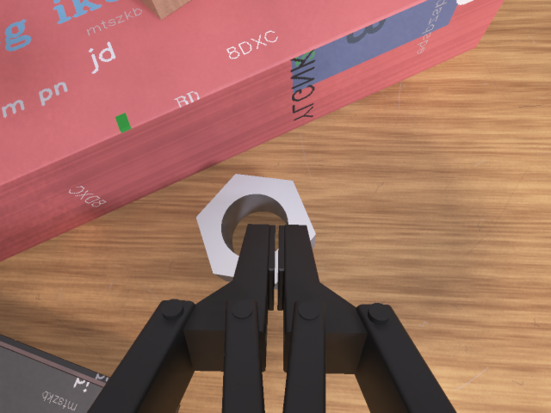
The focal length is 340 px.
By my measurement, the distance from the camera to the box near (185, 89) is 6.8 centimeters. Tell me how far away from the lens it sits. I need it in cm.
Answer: 6.8 centimeters
